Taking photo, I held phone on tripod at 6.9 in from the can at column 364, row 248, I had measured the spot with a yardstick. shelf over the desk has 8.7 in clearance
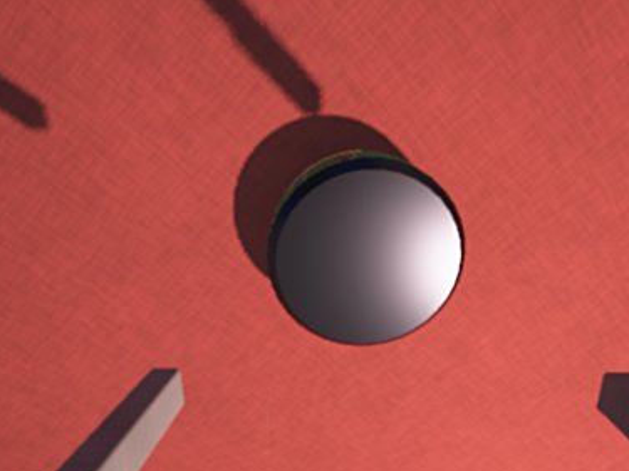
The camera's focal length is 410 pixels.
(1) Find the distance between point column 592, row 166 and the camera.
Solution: The camera sees point column 592, row 166 at a depth of 8 in.
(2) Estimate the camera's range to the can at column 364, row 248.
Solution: The range from the camera to the can at column 364, row 248 is 6.9 in.
